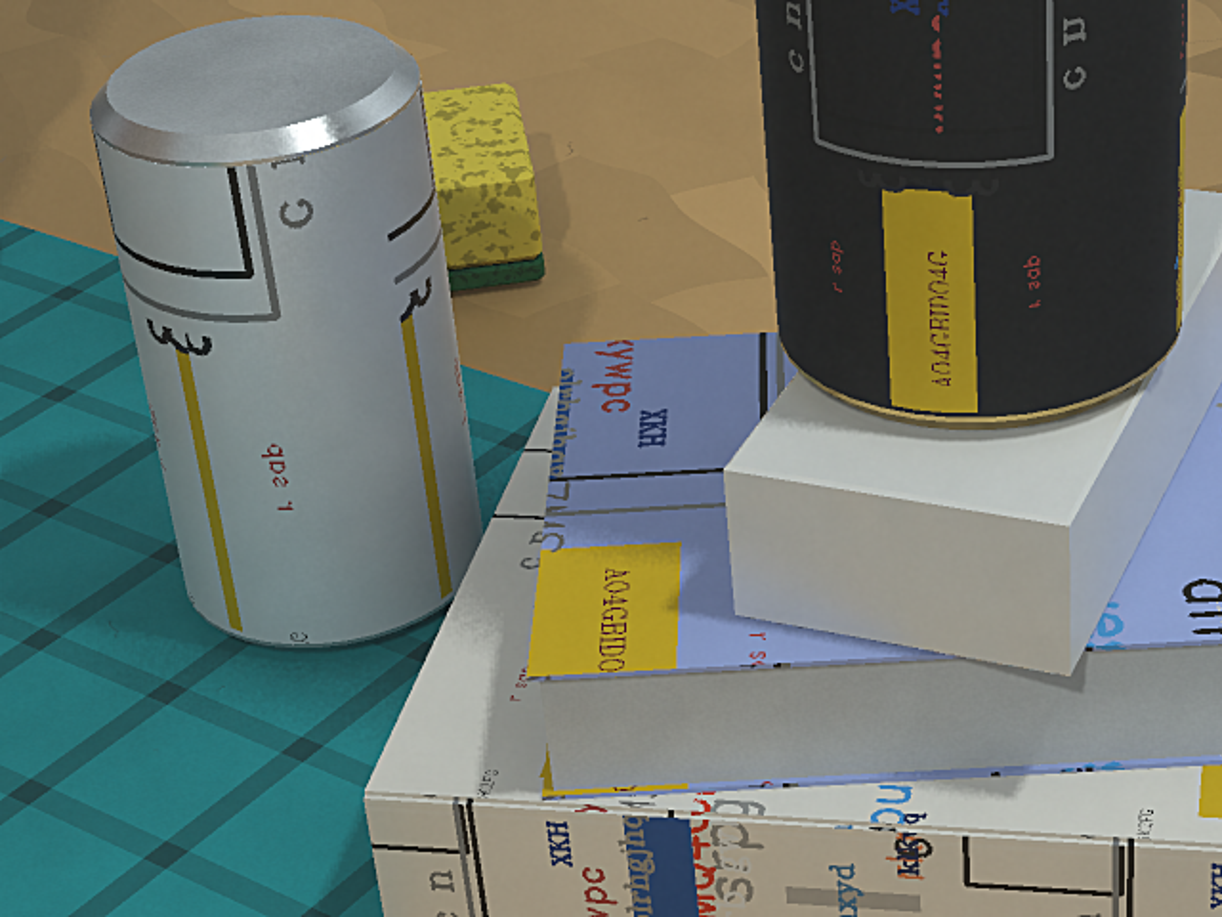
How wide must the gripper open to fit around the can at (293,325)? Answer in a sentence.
In reality, the can at (293,325) is 2.5 inches wide.
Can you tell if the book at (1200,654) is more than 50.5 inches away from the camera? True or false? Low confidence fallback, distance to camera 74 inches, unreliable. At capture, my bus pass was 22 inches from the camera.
false
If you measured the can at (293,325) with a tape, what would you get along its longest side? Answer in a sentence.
The longest visible dimension of the can at (293,325) is 5.2 inches.
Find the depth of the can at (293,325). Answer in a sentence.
The range from the camera to the can at (293,325) is 22.1 inches.
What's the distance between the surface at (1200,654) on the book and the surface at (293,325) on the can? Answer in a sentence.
In the real scene, the surface at (1200,654) on the book and the surface at (293,325) on the can are separated by 7.6 inches, point to point.
